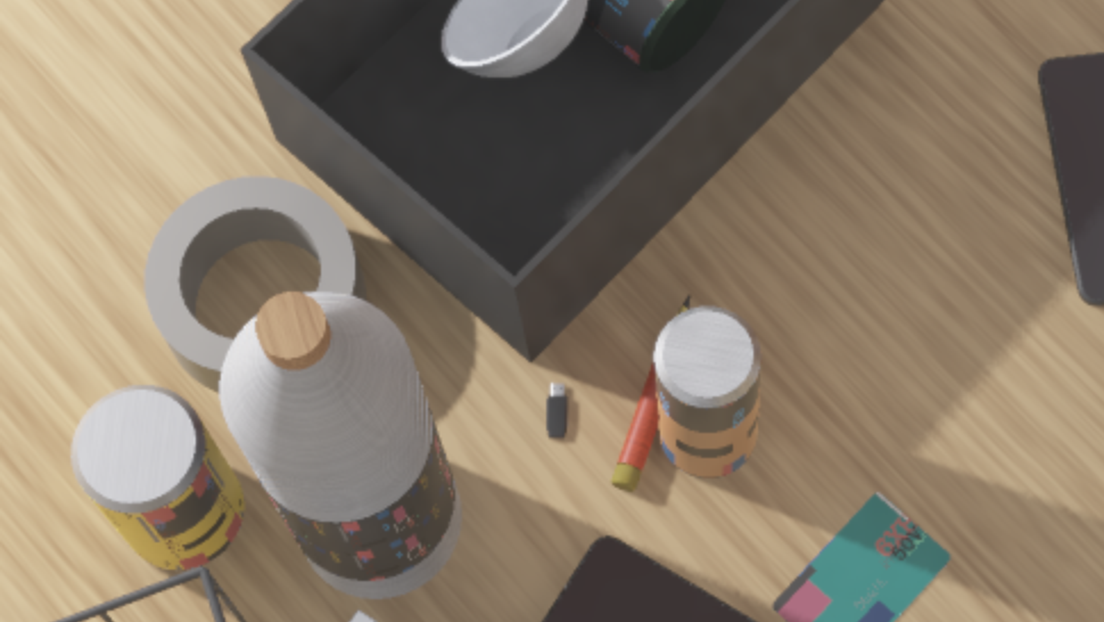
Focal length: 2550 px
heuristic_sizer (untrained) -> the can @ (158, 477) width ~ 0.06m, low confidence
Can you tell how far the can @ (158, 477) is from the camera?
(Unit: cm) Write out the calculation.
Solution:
Actual size: about 6.1 cm
Endpoints: (108, 515), (210, 439)
Size in pixels = sqrt((210 - 108)^2 + (515 - 439)^2) = 127 px
Distance from the camera = focal length * actual size / size in pixels = 2550 * 6.1 / 127 = 122.5 cm
